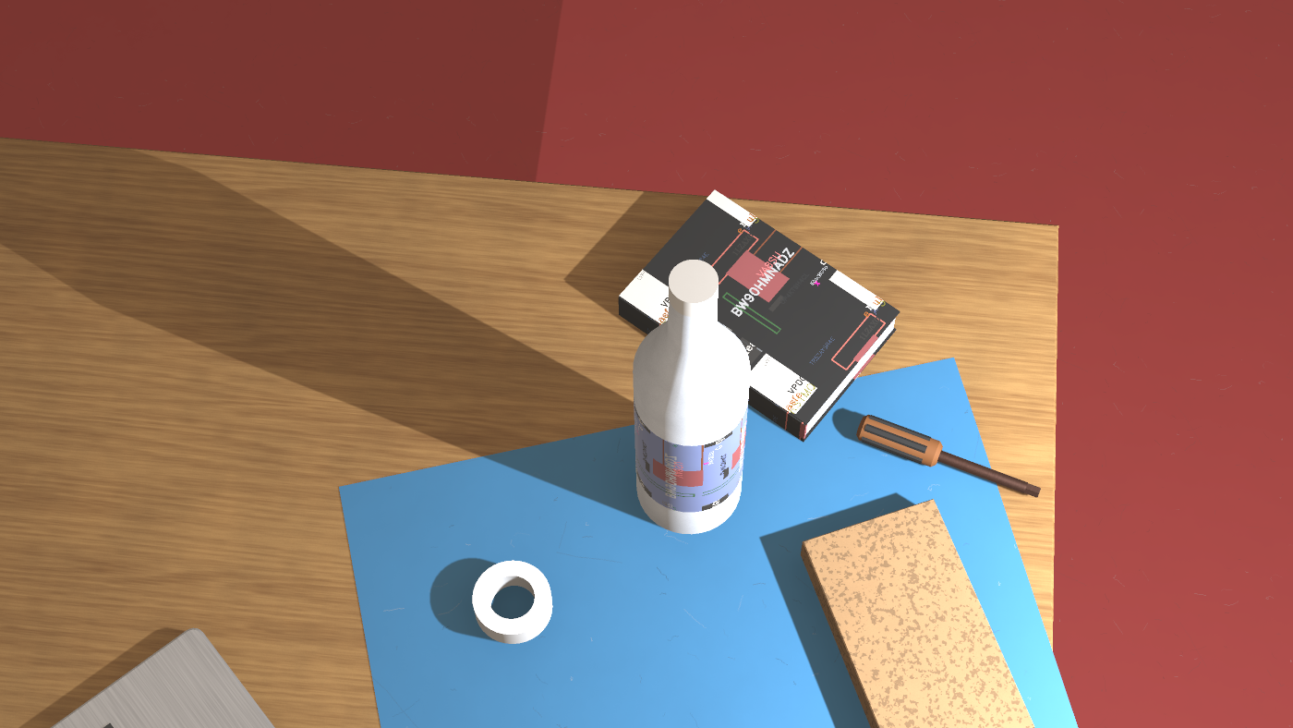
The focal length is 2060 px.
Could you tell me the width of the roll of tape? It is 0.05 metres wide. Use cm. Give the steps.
Actual span ≈ 5.0 cm (as stated)
So the width is 5.0 cm.
